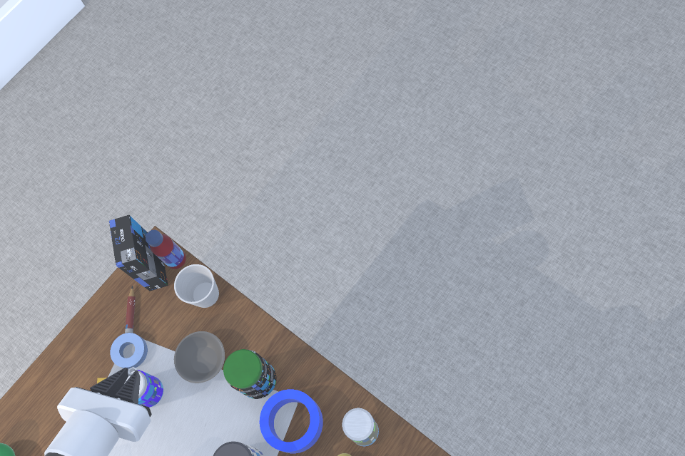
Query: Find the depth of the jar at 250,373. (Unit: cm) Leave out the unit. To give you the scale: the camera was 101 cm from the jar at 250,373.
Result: 101
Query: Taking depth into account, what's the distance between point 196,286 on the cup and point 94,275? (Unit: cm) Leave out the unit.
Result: 72.3
